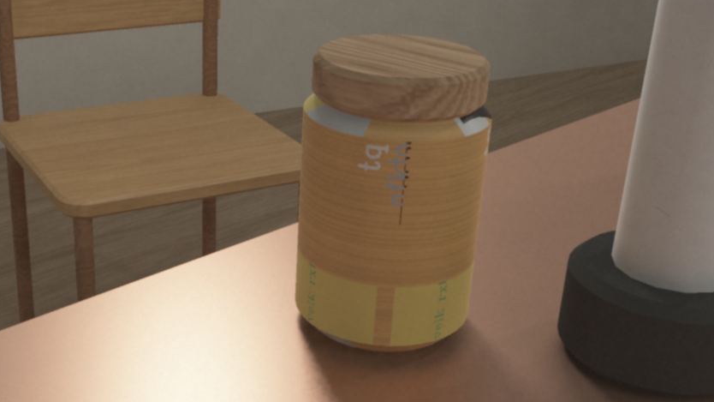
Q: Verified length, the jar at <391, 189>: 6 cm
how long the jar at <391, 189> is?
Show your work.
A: Physical size = 6.0 cm (your figure)
No estimate is needed, so the answer is 6.0 cm.
